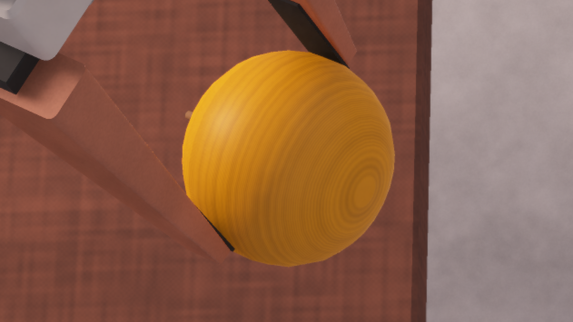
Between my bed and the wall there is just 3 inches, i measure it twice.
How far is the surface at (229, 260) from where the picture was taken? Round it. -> About 51 inches.
